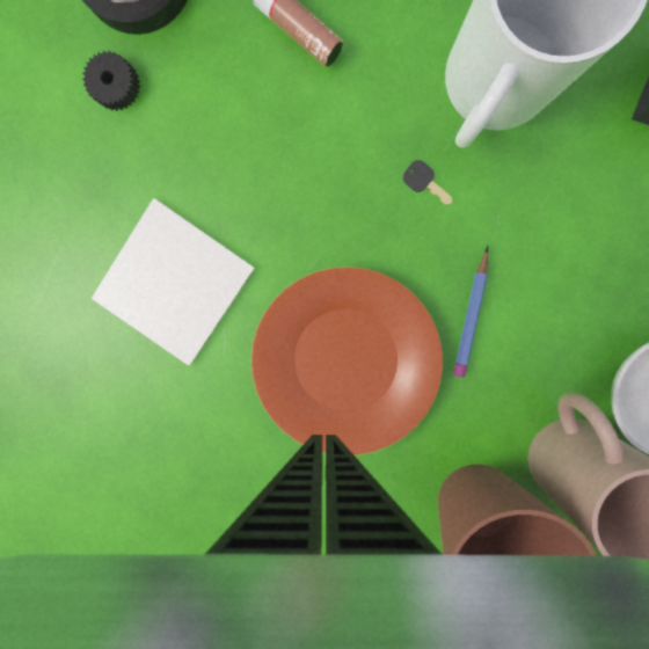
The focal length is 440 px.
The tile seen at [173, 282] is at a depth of 35.7 cm.
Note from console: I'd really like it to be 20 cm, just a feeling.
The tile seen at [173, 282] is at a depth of 35.7 cm.
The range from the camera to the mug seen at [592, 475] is 27.8 cm.
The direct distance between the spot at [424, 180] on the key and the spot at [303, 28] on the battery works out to 13.9 cm.
